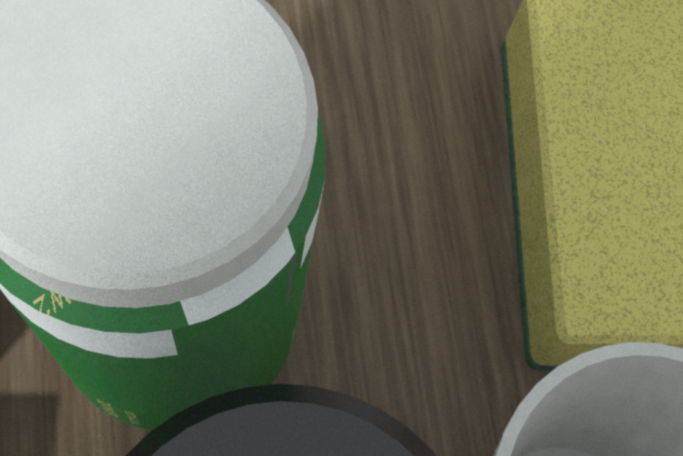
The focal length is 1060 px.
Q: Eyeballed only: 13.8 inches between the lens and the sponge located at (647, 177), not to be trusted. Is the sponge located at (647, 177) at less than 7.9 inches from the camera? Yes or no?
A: No
